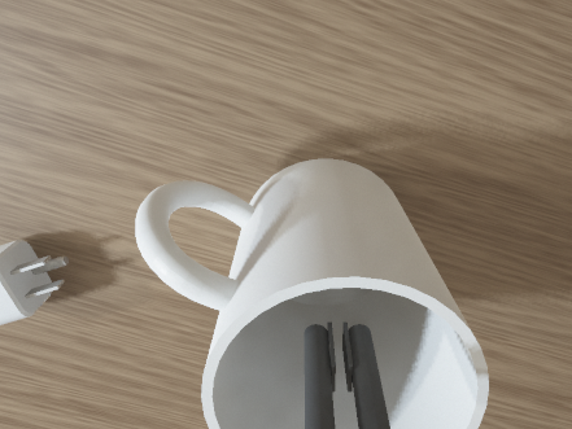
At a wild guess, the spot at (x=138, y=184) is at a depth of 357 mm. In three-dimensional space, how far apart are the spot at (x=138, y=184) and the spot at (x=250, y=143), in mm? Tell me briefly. Between the spot at (x=138, y=184) and the spot at (x=250, y=143), the distance is 56 mm.
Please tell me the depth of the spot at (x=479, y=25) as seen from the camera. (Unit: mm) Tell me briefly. The spot at (x=479, y=25) sits 187 mm from the camera.
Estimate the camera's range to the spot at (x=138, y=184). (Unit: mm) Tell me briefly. The camera sees the spot at (x=138, y=184) at a depth of 216 mm.
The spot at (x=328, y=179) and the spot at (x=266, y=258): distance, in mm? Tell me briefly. The distance from the spot at (x=328, y=179) to the spot at (x=266, y=258) is 57 mm.
